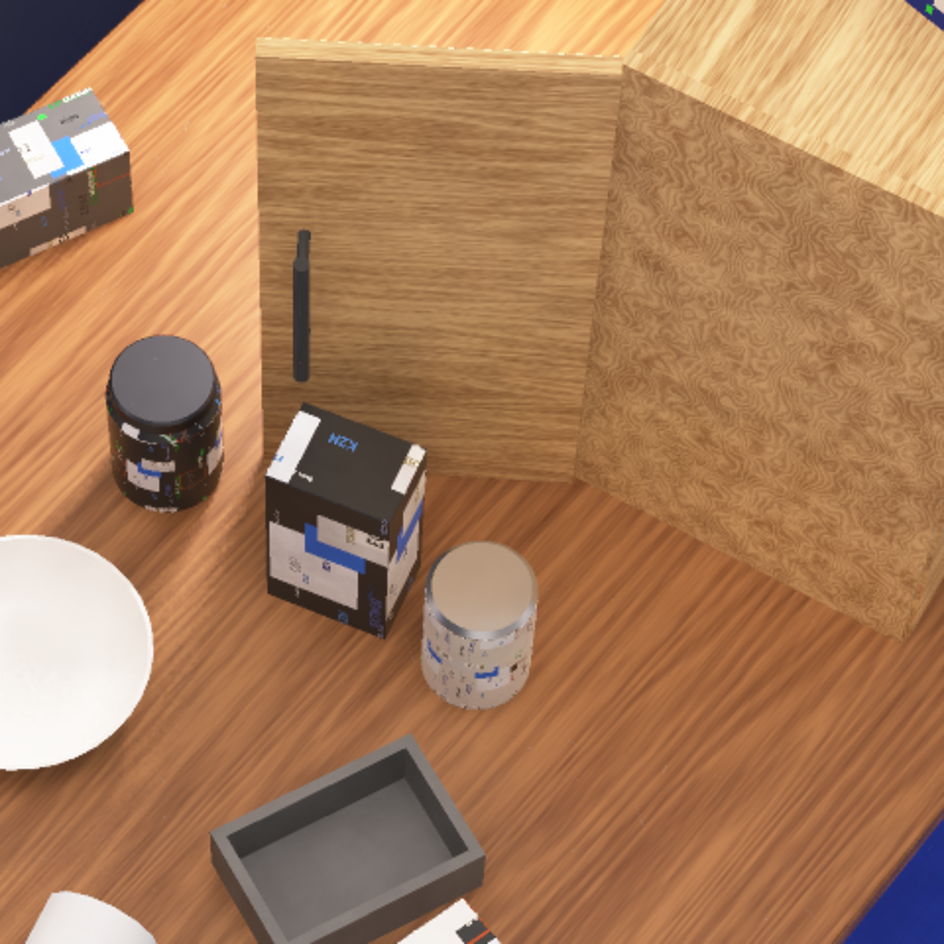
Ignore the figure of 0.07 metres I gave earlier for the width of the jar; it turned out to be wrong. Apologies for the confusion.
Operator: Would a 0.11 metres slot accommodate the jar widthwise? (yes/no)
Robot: Yes
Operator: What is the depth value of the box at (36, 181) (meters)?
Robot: 2.62
